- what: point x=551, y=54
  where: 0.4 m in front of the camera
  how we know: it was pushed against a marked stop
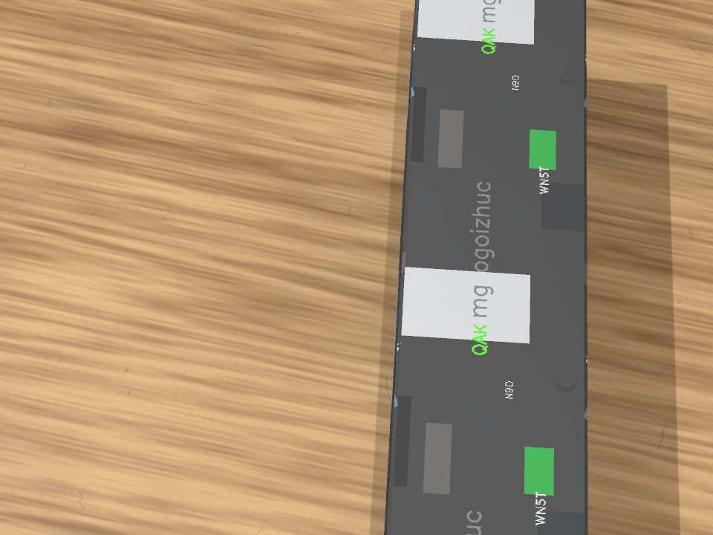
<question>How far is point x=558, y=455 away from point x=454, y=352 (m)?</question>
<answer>0.027</answer>
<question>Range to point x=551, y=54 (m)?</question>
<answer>0.4</answer>
